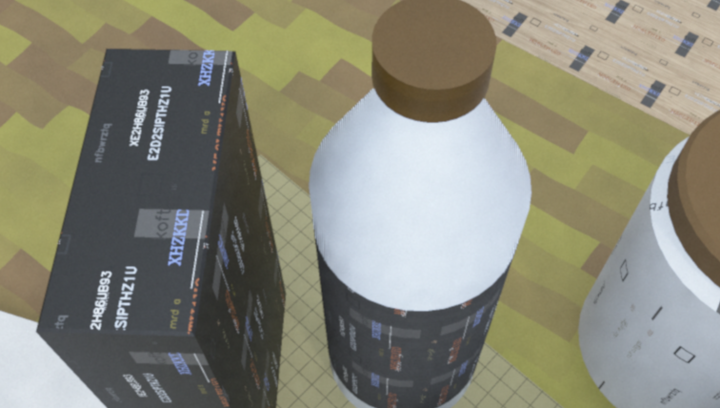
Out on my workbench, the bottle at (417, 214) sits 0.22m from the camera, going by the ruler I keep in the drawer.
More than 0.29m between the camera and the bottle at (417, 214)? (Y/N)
N

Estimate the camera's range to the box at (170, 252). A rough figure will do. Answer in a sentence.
The camera is 0.21m from the box at (170, 252).

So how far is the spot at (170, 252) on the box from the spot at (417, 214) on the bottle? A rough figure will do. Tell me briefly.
Straight line: 0.07m.

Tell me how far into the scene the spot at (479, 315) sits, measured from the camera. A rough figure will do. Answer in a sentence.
The camera is 0.27m from the spot at (479, 315).

